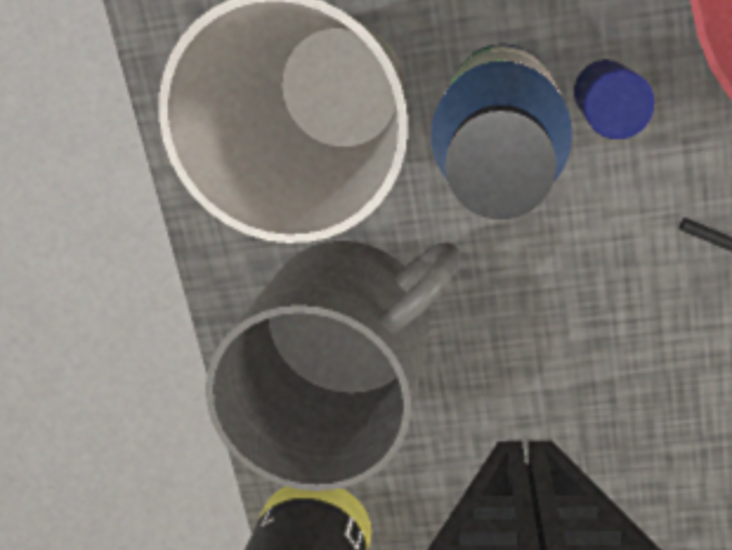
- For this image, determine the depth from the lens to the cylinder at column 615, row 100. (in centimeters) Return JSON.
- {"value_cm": 28.7}
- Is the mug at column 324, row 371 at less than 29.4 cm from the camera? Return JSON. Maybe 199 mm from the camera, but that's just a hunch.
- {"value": false}
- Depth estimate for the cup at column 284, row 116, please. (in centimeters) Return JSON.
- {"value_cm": 35.2}
